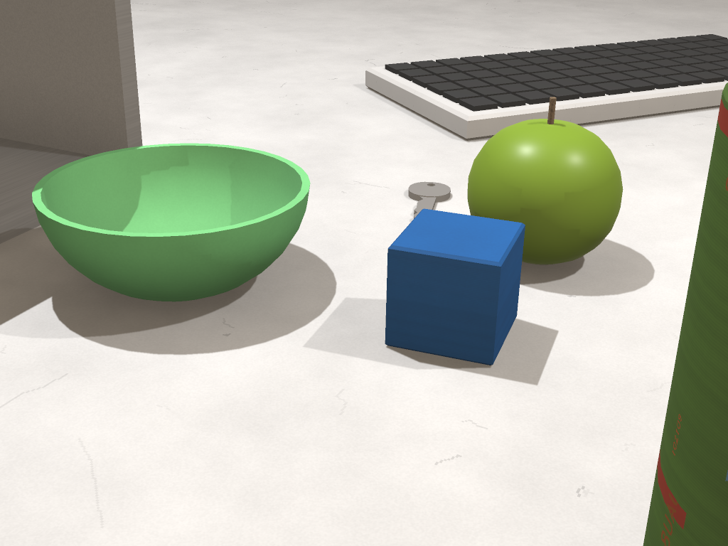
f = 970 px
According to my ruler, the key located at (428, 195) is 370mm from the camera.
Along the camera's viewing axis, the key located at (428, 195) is 370mm out.
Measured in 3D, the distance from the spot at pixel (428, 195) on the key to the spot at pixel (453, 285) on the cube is 122mm.
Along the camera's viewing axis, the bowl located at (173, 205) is 329mm out.
